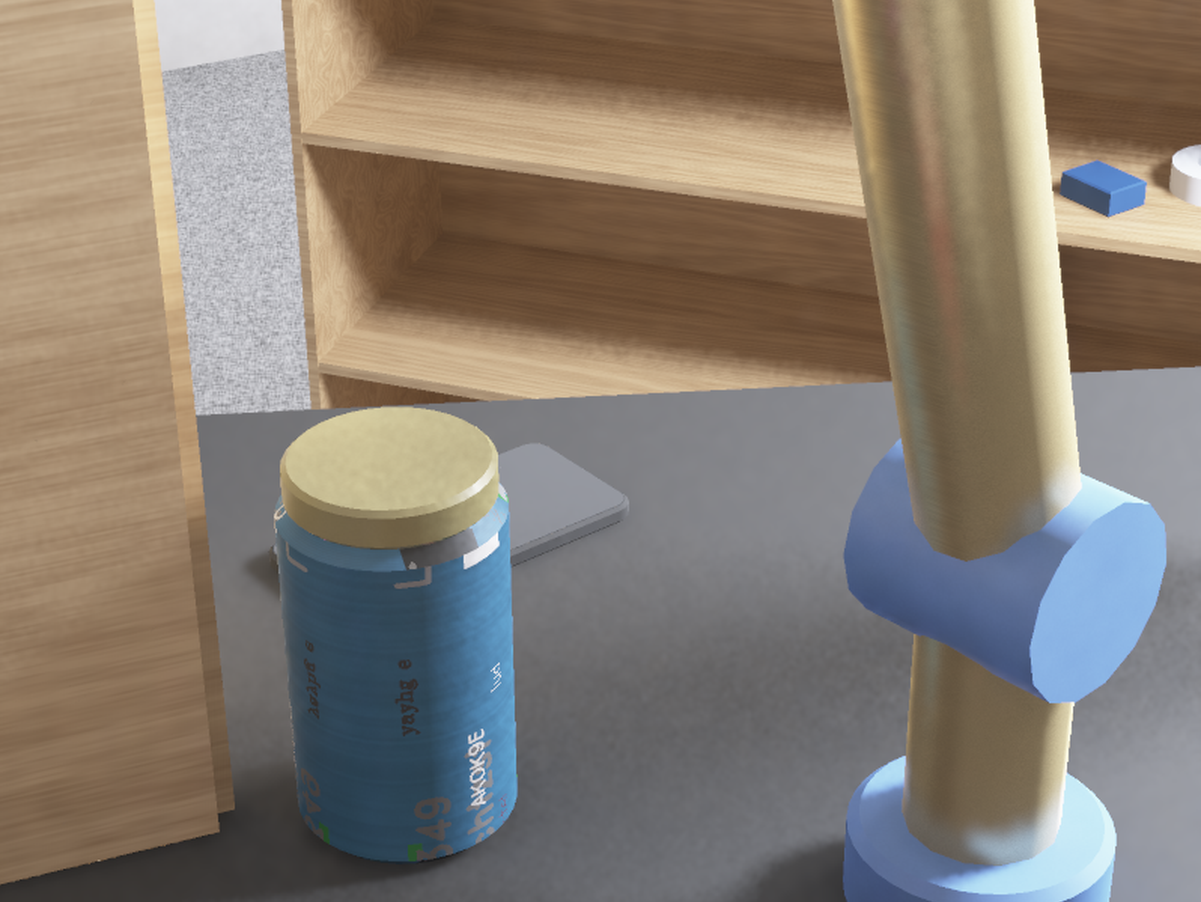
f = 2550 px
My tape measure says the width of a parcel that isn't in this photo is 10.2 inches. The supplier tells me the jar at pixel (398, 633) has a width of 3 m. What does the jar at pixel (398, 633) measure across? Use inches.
Roughly 3 inches. The 3 m figure must have the wrong number or unit.
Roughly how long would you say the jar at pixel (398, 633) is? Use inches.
6.2 inches
